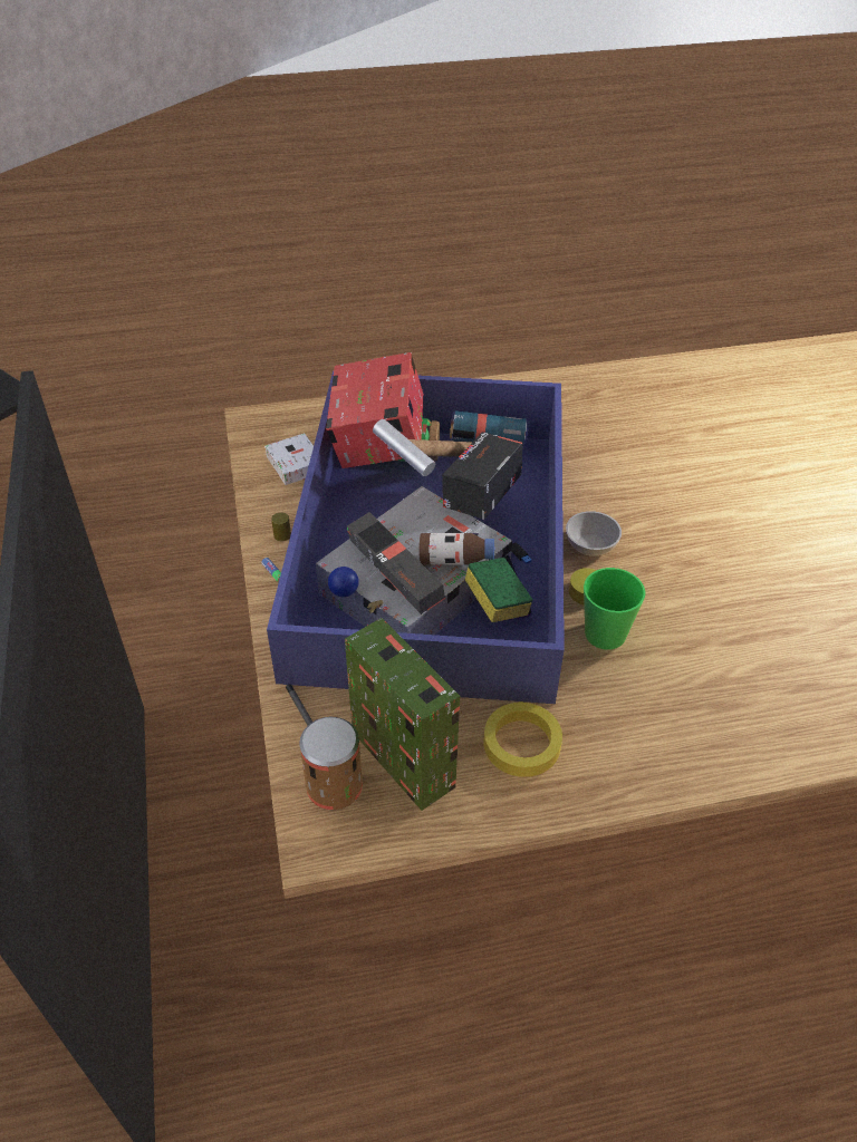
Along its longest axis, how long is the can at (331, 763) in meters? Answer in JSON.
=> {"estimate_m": 0.12}
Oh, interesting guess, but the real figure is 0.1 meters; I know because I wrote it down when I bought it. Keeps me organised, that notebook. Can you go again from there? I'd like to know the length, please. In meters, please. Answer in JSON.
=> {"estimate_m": 0.1}
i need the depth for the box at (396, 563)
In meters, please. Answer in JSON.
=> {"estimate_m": 1.2}
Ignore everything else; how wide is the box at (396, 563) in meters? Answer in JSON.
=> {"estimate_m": 0.04}
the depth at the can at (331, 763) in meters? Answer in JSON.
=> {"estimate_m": 1.01}
